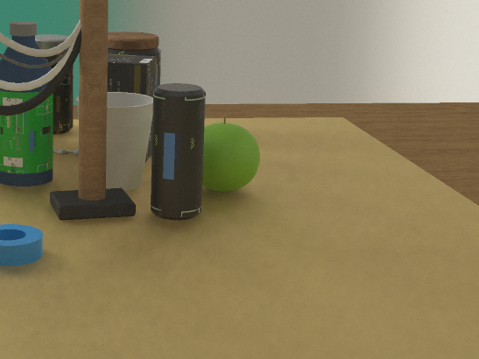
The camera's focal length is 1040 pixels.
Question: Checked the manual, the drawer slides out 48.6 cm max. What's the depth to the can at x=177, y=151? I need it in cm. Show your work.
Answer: Physical span ≈ 5.2 cm
Opposite edges: (152, 150), (203, 152)
Apparent span = √((203 - 152)² + (152 - 150)²) = 51 px
Distance = focal length × physical span / apparent span = 1040 × 5.2 / 51 = 106.0 cm
